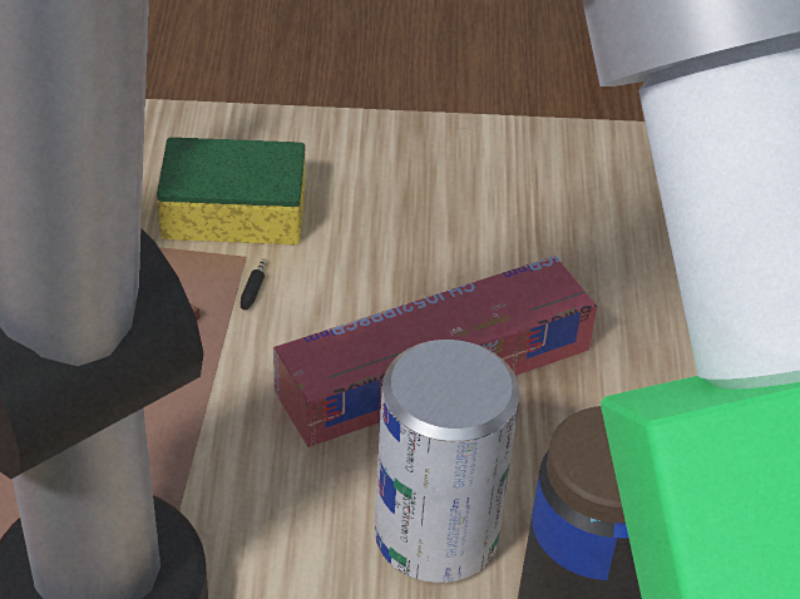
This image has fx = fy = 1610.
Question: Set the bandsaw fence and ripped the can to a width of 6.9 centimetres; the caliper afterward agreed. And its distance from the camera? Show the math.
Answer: Real size ≈ 6.9 cm, as given
Opposite edges: (378, 454), (508, 468)
Size in the image = sqrt((508 - 378)^2 + (468 - 454)^2) = 131 px
Depth = focal length * real size / size in the image = 1610 * 6.9 / 131 = 84.8 cm
